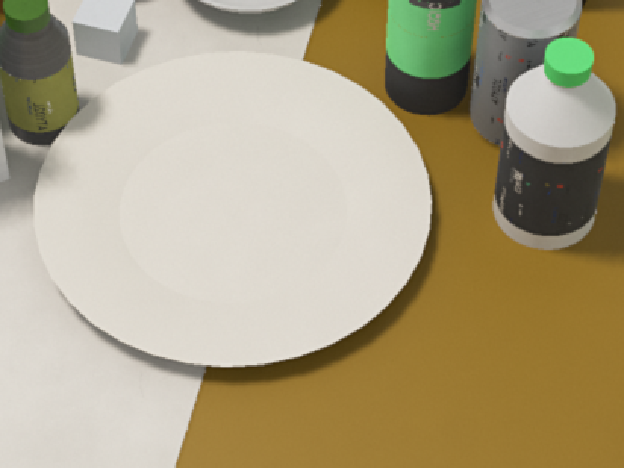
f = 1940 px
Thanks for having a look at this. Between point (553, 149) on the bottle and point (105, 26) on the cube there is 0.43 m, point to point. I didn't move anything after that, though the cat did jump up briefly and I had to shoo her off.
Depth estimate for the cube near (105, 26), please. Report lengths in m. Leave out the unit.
1.69

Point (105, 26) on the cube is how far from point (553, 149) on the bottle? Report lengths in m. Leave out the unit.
0.43

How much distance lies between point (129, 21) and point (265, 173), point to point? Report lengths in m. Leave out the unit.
0.2

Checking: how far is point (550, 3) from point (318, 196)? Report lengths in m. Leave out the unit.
0.25

